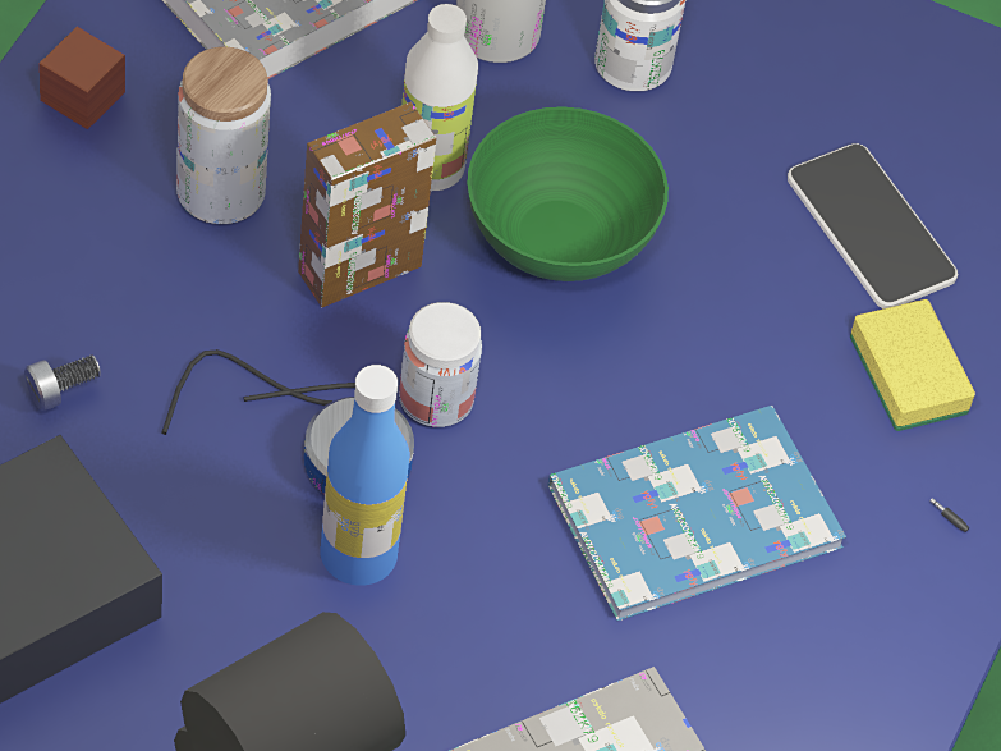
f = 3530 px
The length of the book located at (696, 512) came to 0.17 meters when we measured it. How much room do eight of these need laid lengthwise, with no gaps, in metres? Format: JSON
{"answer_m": 1.36}
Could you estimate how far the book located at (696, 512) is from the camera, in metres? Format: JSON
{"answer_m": 2.37}
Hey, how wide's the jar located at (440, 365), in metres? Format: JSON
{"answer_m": 0.05}
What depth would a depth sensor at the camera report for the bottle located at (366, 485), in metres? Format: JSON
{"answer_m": 2.25}
